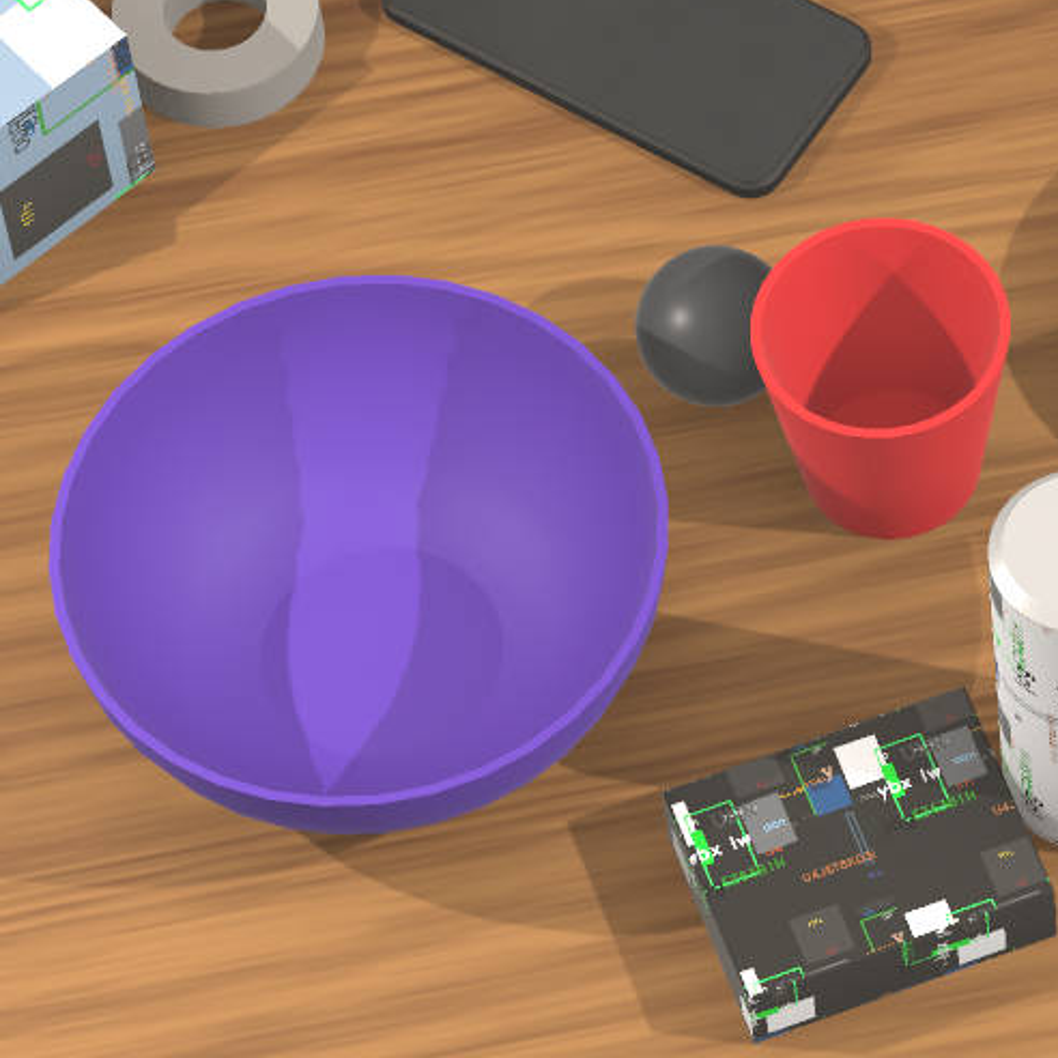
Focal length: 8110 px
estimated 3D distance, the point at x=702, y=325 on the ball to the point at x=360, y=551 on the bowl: 0.12 m
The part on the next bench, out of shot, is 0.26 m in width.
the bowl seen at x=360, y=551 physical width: 0.18 m
